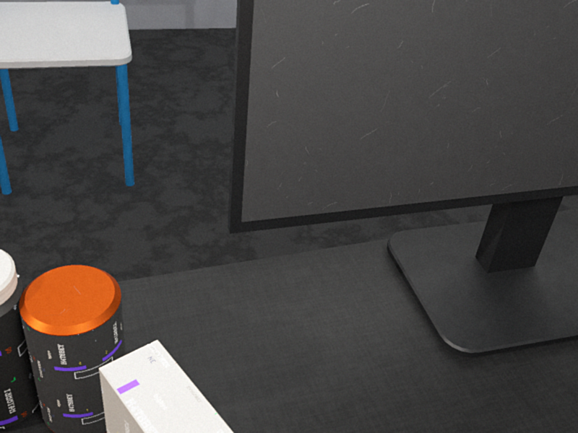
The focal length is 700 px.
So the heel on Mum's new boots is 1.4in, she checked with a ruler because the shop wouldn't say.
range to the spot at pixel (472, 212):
91.6in
